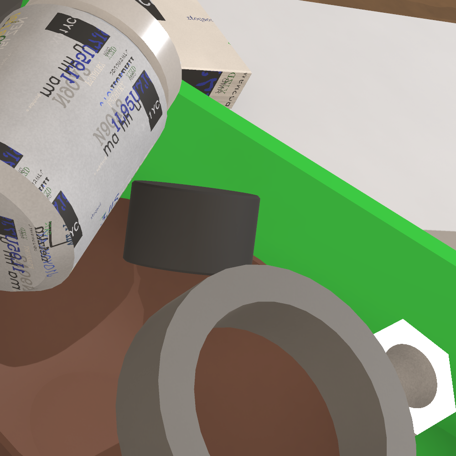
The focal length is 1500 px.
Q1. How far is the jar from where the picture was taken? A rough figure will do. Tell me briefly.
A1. Roughly 47 centimeters from the viewpoint.

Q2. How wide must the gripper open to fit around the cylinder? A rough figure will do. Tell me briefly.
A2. Around 5 centimeters across.

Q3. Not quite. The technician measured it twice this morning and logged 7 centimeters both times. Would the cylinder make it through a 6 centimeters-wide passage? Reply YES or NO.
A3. NO.

